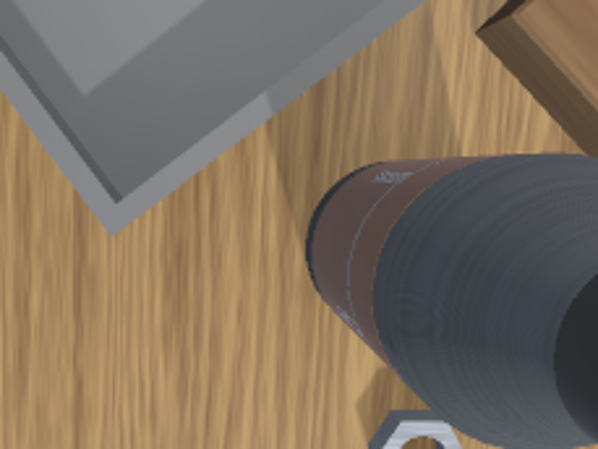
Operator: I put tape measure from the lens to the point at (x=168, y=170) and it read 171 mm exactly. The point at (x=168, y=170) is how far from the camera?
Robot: 171 mm
